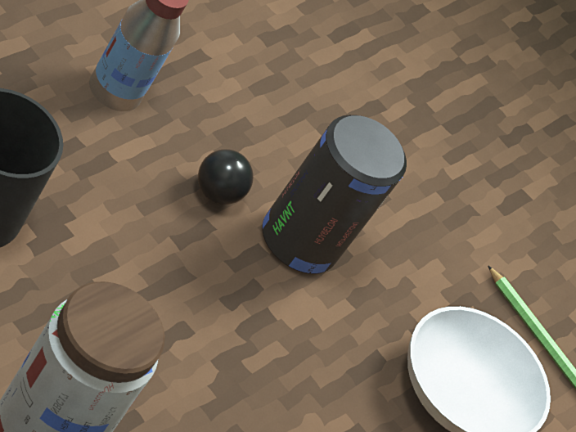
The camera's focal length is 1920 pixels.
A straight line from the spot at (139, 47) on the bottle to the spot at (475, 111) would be 37 centimeters long.
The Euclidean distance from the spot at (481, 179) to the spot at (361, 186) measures 26 centimeters.
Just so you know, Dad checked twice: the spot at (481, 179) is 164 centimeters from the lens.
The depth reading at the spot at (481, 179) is 164 centimeters.
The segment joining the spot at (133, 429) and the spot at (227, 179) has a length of 23 centimeters.
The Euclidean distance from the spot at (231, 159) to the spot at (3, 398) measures 30 centimeters.
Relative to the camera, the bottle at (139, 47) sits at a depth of 145 centimeters.
